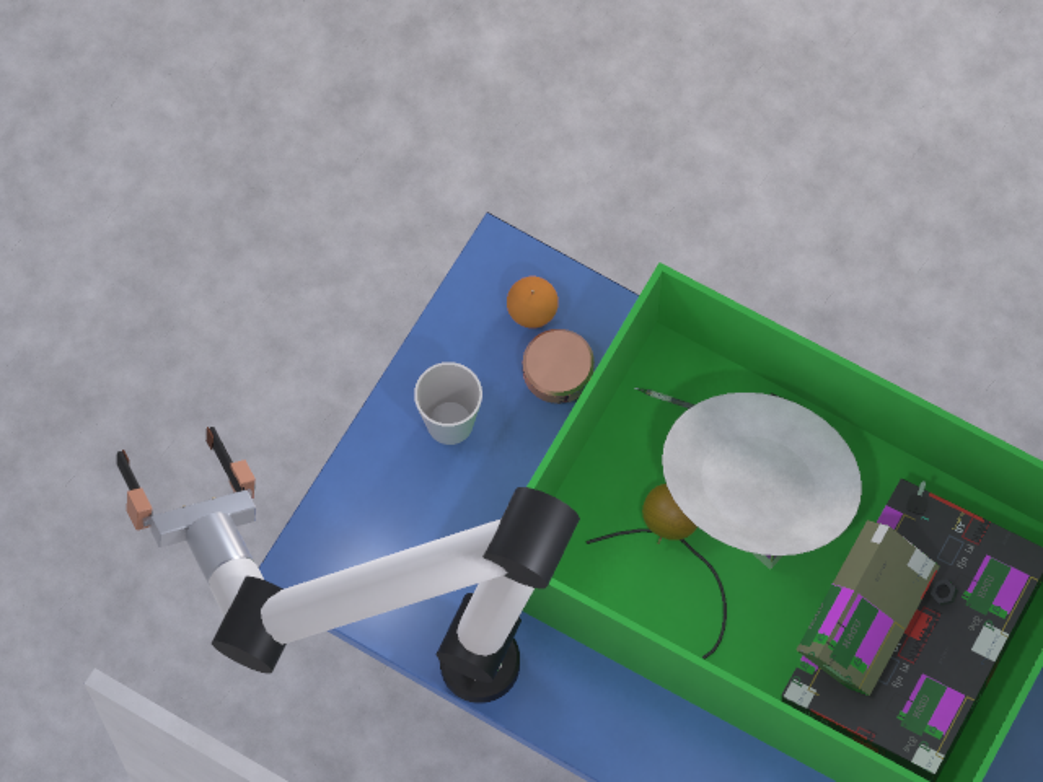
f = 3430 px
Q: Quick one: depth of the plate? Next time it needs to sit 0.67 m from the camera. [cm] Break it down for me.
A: Actual size: about 23.2 cm
Opposite edges: (665, 441), (858, 506)
Size in the image = sqrt((858 - 665)^2 + (506 - 441)^2) = 204 px
Distance from the camera = focal length * actual size / size in the image = 3430 * 23.2 / 204 = 390.1 cm
